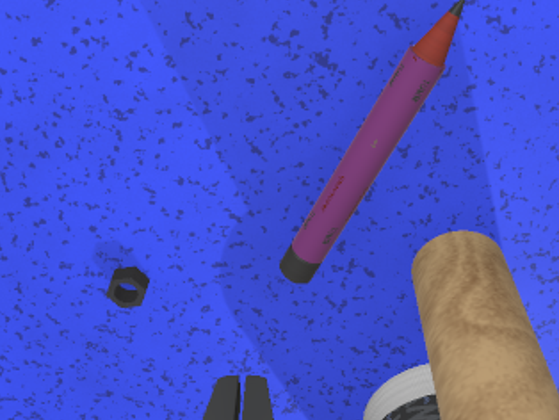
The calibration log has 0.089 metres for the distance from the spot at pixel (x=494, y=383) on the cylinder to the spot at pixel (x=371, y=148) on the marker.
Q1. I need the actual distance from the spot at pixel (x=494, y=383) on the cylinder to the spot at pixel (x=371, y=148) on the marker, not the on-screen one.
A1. I get 0.089 metres.

